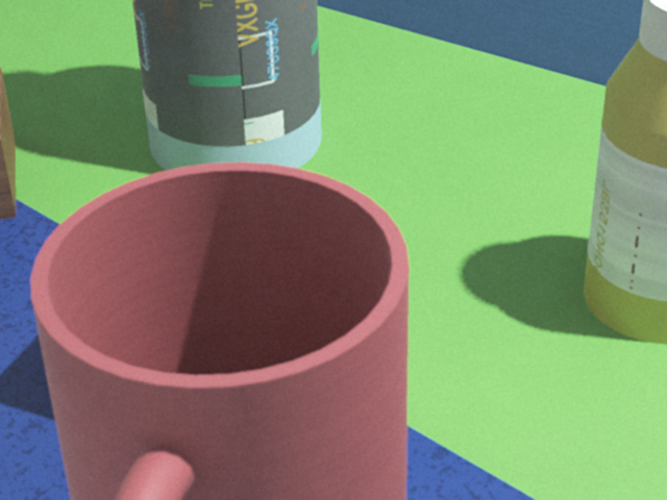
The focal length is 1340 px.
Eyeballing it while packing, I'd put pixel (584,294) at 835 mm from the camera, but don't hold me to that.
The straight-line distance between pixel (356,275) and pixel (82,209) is 55 mm.
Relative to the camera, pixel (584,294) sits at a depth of 389 mm.
